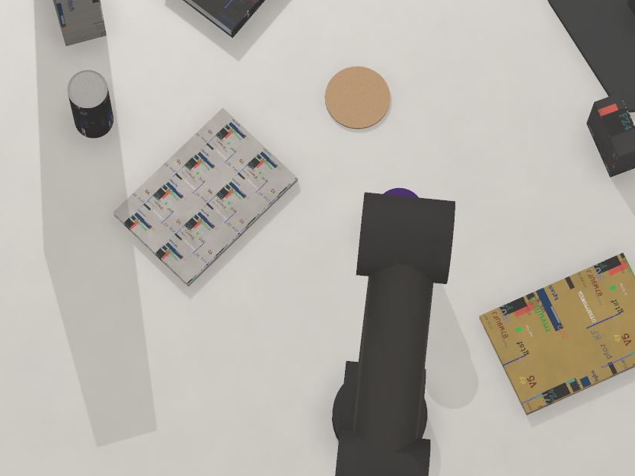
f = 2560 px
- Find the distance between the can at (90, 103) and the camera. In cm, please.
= 335
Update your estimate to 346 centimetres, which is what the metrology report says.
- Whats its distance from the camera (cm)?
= 346
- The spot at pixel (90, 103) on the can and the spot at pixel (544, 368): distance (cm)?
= 71
